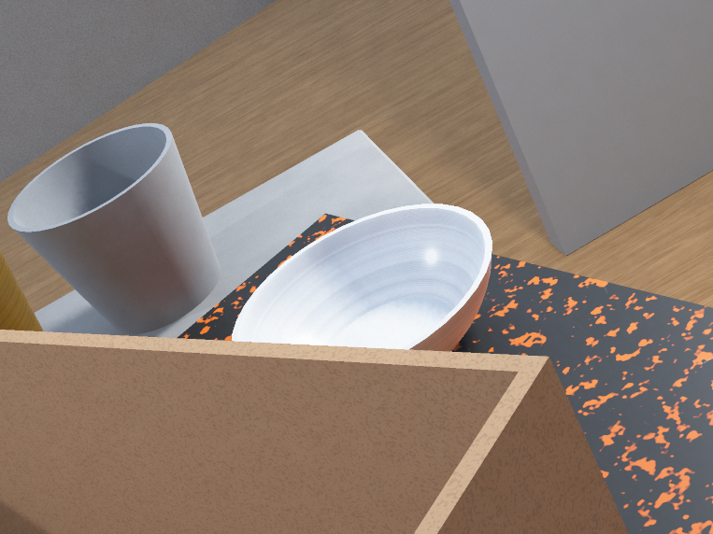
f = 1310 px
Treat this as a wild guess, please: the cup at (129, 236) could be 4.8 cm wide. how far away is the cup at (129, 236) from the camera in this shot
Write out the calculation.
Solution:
Actual span ≈ 7.5 cm
Opposite edges: (55, 269), (195, 199)
Span in the image = sqrt((195 - 55)^2 + (269 - 199)^2) = 157 px
Distance = focal length * actual span / span in the image = 1310 * 7.5 / 157 = 62.6 cm
